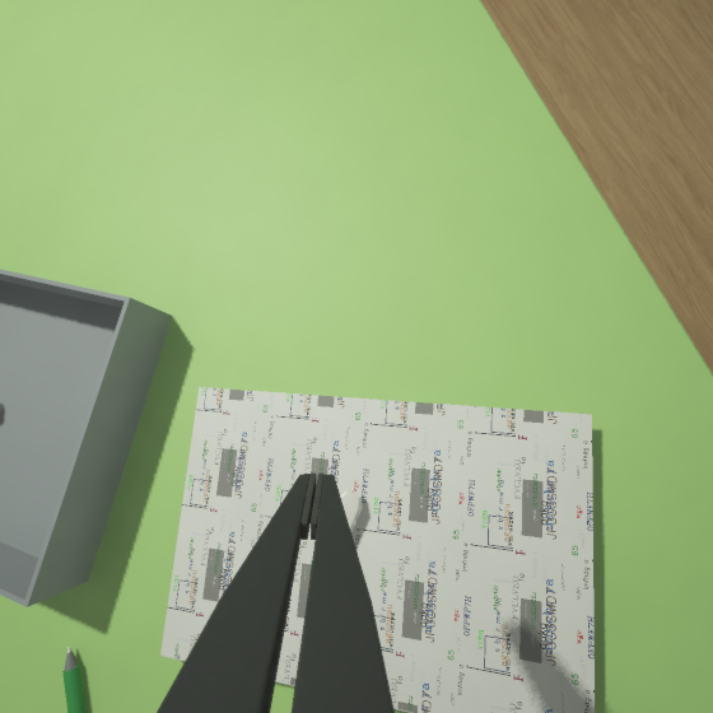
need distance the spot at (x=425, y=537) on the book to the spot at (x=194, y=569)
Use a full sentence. Measured in 3D, the distance from the spot at (x=425, y=537) on the book to the spot at (x=194, y=569) is 14.1 cm.
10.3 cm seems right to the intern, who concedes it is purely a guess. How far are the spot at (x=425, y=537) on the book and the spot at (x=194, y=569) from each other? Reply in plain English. Straight-line distance, the spot at (x=425, y=537) on the book to the spot at (x=194, y=569): 14.1 cm.
